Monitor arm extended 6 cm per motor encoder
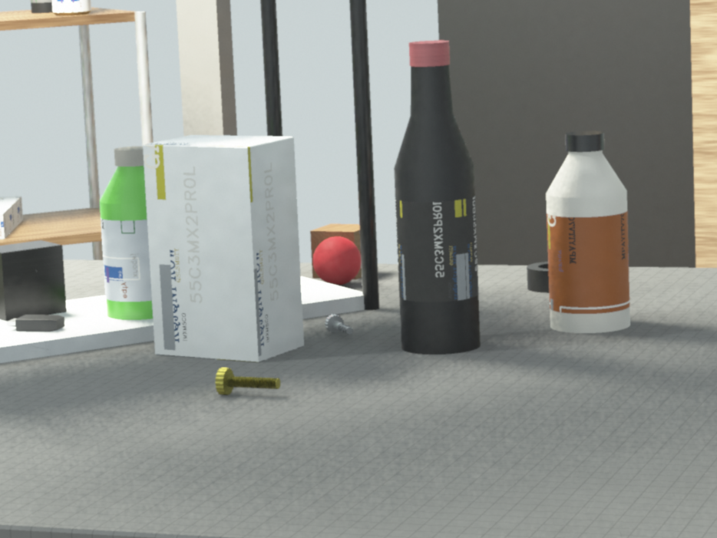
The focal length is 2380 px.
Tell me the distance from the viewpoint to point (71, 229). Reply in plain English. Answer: 335 cm, roughly.
